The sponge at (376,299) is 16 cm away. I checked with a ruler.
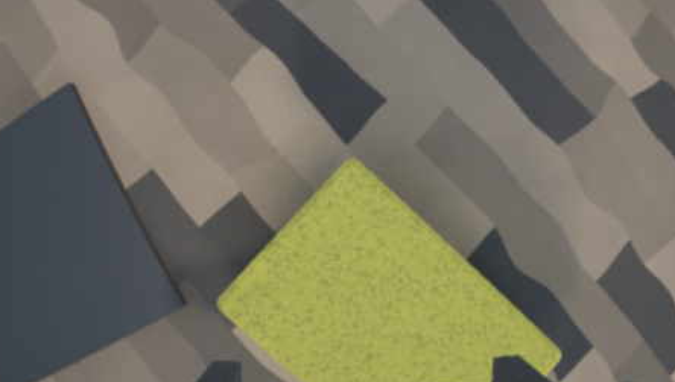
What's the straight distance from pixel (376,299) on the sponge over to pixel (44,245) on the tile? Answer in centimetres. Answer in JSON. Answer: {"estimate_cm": 12}
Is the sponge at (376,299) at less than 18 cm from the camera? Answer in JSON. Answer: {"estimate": true}
